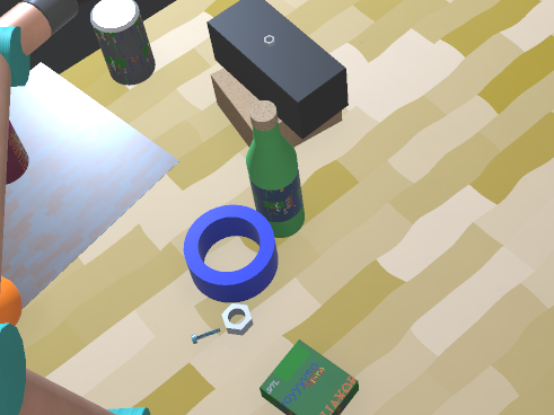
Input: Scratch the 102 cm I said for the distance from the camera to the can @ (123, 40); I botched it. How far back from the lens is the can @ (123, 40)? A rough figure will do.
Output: around 133 cm
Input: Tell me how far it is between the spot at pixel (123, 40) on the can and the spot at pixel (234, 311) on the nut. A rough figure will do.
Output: around 40 cm
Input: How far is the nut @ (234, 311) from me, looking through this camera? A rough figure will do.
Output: around 121 cm
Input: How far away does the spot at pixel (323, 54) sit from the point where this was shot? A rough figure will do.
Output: around 123 cm
